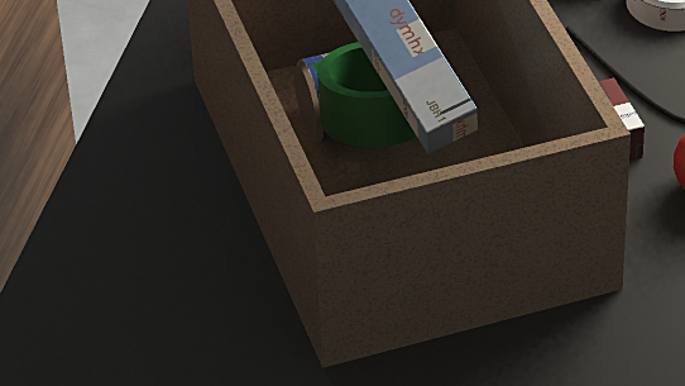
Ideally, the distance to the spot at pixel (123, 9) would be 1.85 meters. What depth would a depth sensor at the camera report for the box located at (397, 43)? 2.12 meters
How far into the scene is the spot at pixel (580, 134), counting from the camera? 2.03 meters
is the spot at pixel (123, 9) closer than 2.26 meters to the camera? nope
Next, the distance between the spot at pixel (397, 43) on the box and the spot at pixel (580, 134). 0.18 meters
